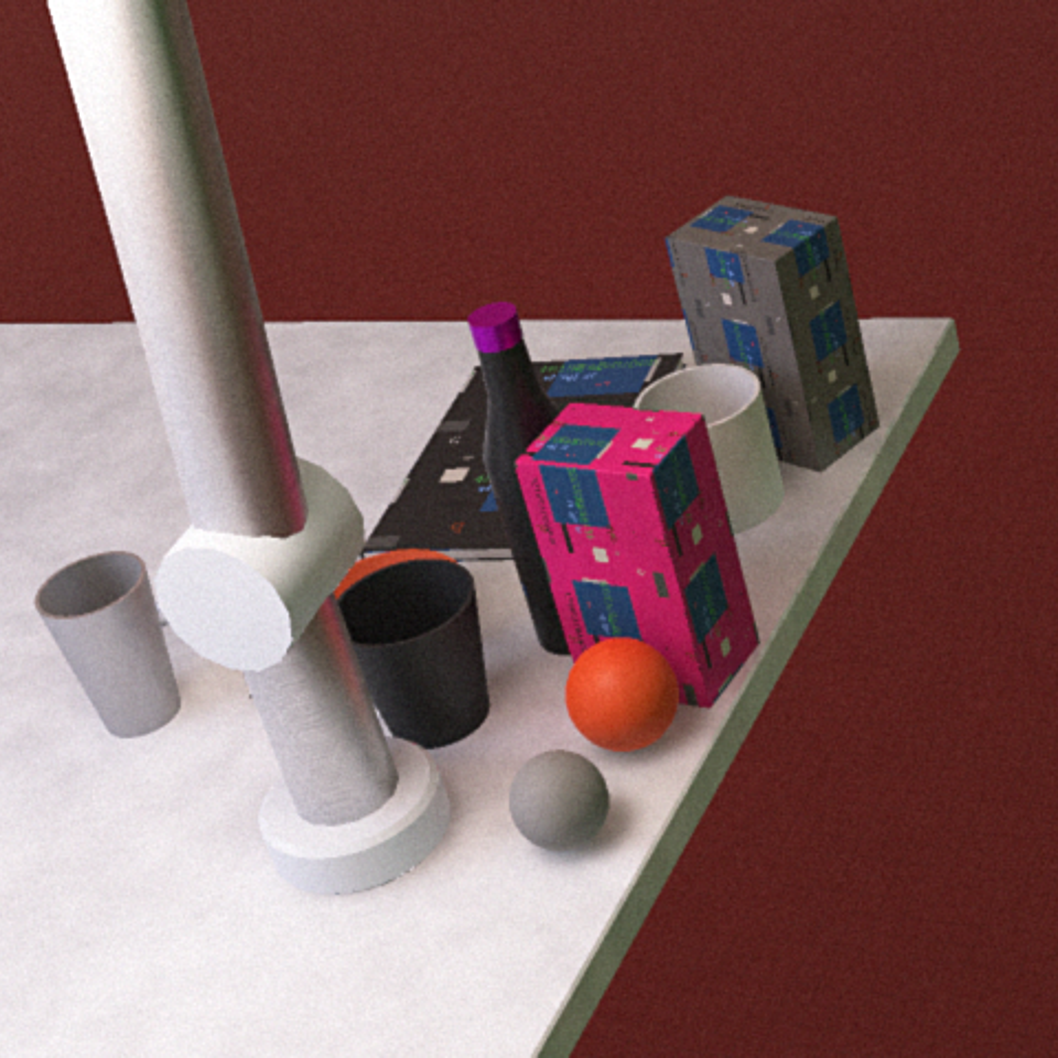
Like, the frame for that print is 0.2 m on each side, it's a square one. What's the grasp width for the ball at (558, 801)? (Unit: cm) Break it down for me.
Depth ≈ 136.1 cm
Opposite edges: (510, 800), (607, 800)
Size in pixels = 607 - 510 = 97 px
Focal length ≈ 2450 px
Real size = depth * size in pixels / focal length = 136.1 * 97 / 2450 = 5.4 cm
